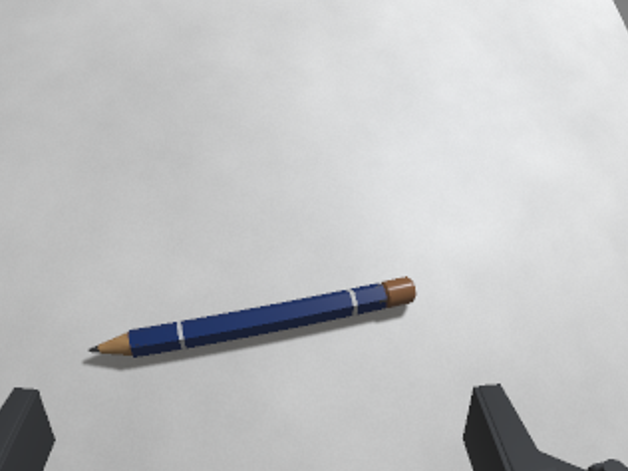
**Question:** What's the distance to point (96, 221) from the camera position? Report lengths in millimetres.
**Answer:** 174

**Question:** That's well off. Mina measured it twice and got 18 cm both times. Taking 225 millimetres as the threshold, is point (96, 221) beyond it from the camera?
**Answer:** nope

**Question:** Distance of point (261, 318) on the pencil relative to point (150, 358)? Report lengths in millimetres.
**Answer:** 35

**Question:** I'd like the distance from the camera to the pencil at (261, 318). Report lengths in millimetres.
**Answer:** 168

